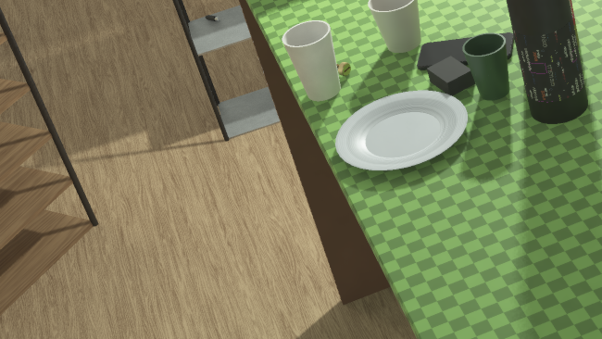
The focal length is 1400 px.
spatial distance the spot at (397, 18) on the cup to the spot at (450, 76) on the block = 0.5 feet
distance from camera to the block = 7.2 feet
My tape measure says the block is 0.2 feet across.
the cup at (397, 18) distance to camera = 7.8 feet
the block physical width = 0.2 feet
